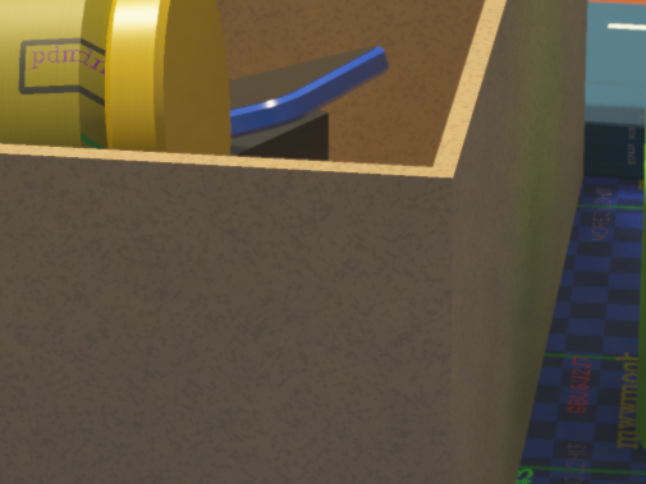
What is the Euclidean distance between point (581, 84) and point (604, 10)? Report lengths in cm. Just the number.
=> 12.4
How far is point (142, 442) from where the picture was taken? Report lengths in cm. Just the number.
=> 84.5
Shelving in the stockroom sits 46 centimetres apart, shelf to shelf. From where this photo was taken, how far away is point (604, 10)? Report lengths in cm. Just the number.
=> 129.9
